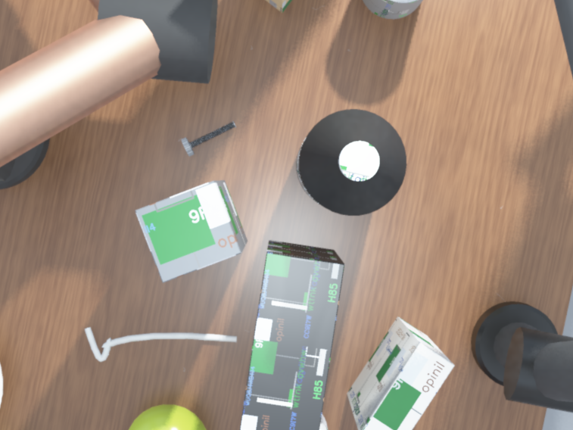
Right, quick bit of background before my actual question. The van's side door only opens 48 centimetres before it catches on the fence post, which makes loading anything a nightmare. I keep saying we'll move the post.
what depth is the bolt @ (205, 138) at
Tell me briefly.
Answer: The distance between the lens and the bolt @ (205, 138) is 121 centimetres.
